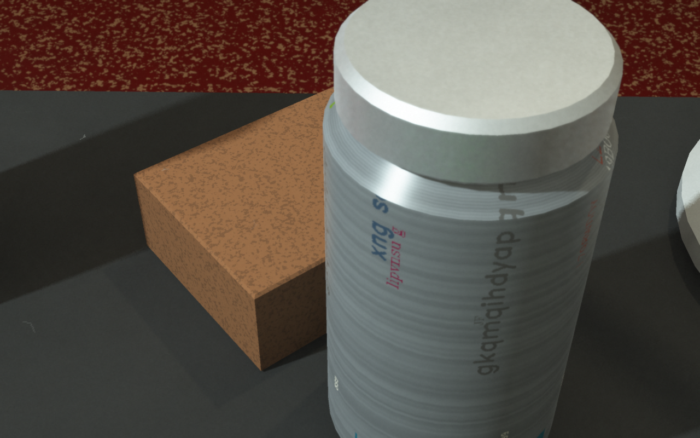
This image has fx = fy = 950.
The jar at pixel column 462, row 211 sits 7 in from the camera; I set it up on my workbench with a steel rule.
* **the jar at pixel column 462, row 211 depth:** 7 in
